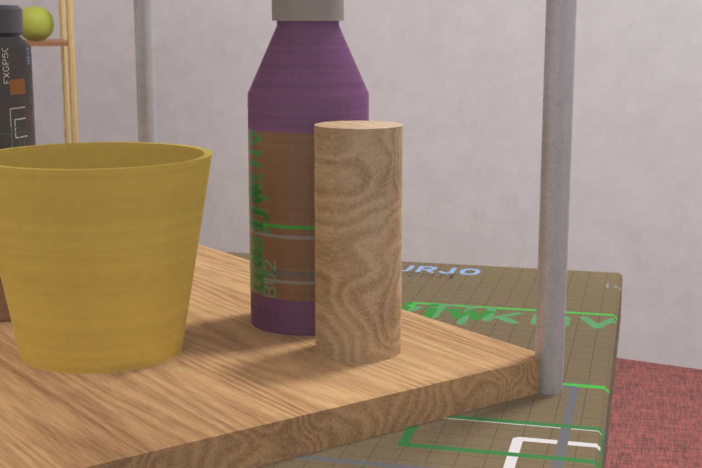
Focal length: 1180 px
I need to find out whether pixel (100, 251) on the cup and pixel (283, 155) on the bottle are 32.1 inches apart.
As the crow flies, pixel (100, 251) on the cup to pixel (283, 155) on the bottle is 3.6 inches.
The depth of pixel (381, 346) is 17.9 inches.
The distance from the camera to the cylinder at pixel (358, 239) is 17.5 inches.
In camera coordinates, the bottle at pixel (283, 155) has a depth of 18.8 inches.
